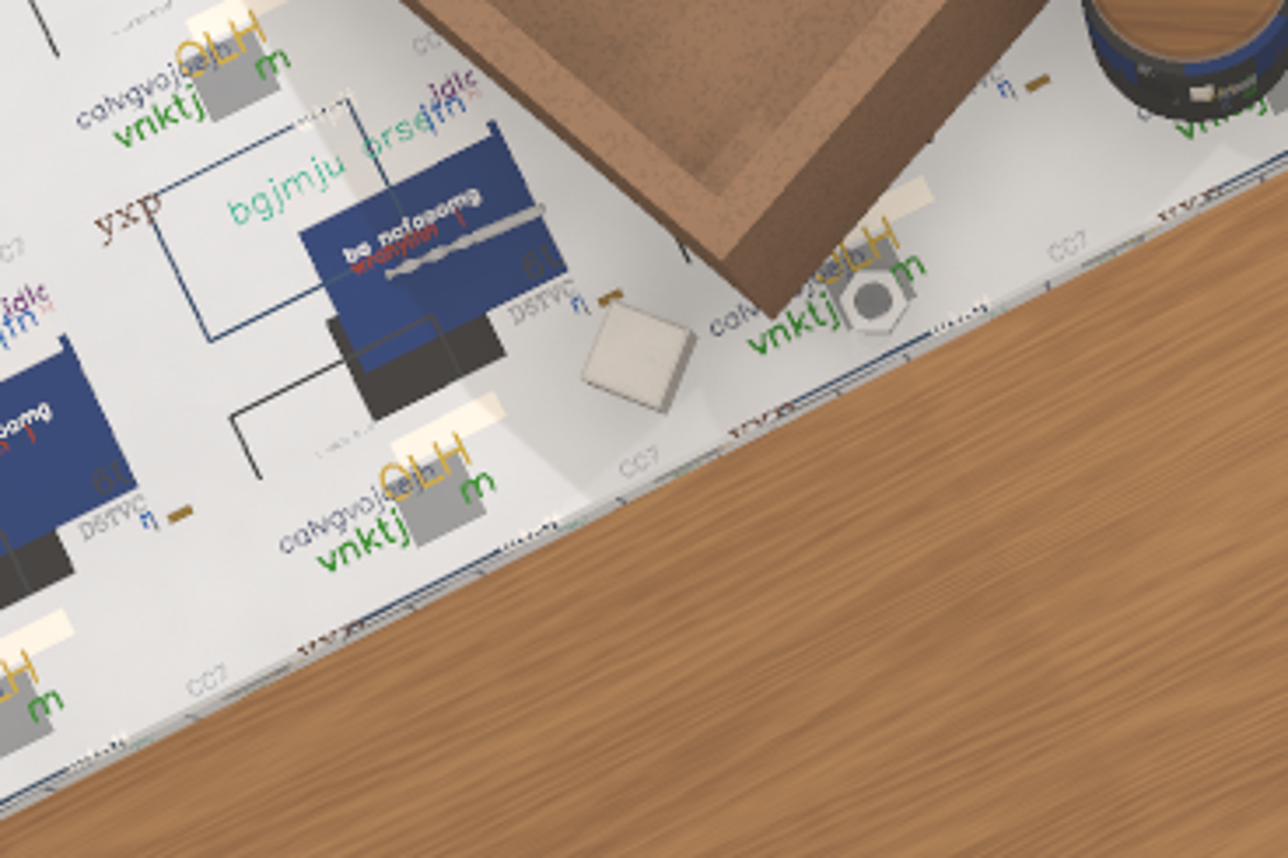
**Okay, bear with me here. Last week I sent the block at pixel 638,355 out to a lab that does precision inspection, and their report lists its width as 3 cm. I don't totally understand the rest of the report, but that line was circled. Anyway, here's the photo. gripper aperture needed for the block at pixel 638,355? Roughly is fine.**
3 cm

